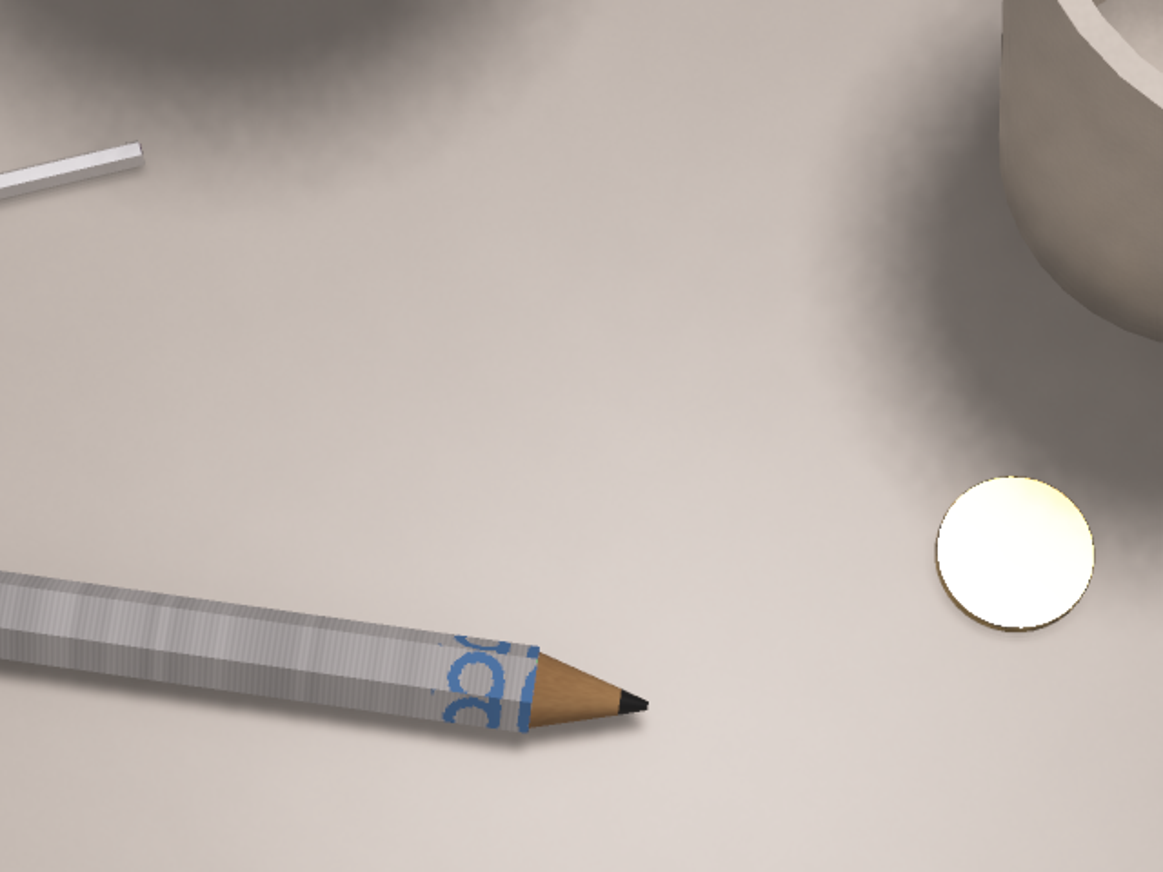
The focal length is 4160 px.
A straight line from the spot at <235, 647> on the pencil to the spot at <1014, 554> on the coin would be 0.094 metres long.
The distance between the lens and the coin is 0.496 metres.
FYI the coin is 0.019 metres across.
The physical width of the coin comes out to 0.019 metres.
